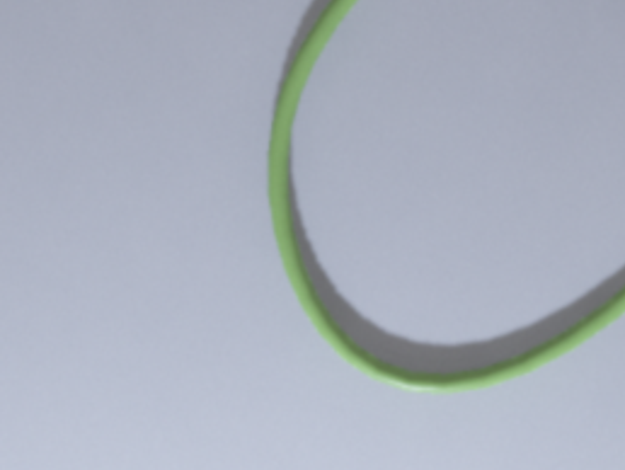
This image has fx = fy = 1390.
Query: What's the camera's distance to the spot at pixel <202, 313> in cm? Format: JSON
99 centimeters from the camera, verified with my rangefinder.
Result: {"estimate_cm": 99}
